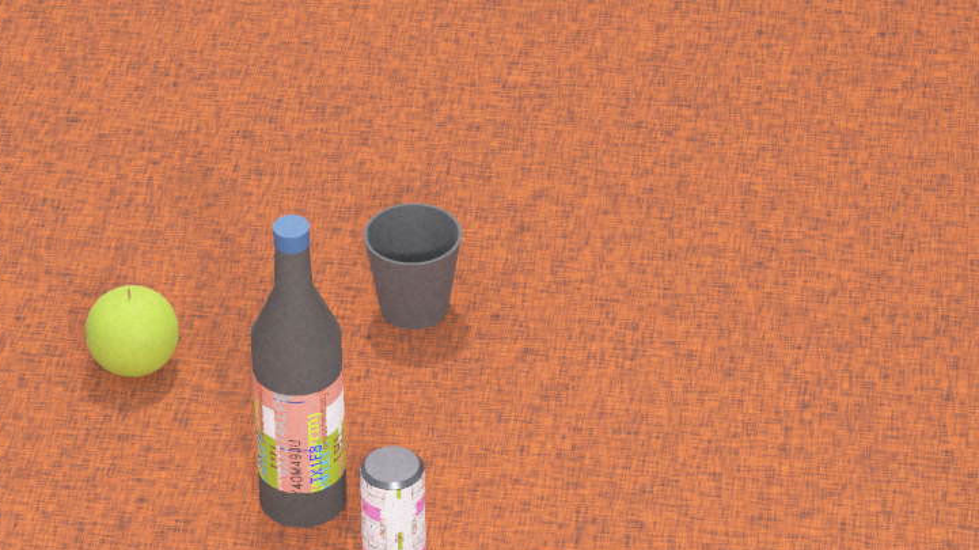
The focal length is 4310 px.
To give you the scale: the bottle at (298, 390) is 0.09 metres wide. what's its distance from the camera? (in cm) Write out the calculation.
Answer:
Physical size = 9.0 cm (from the question)
Edge pixels: (253, 373), (342, 369)
Size in the image = √((342 - 253)² + (373 - 369)²) = 89 px
Depth = focal length × physical size / size in the image = 4310 × 9.0 / 89 = 435.8 cm
